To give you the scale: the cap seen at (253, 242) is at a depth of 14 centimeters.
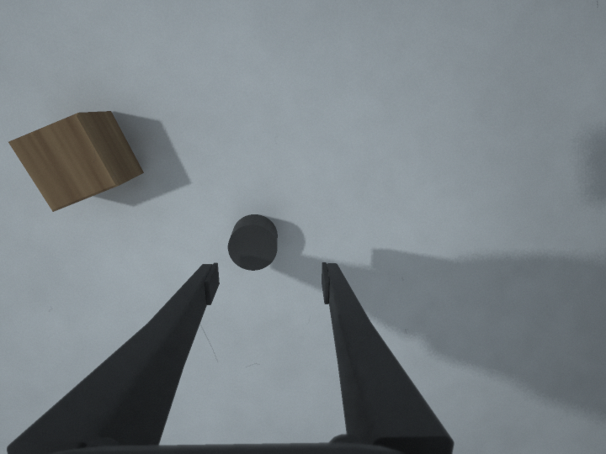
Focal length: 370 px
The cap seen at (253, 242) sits 14 centimeters from the camera.
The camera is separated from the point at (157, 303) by 16 centimeters.
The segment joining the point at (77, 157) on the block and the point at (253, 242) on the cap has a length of 6 centimeters.
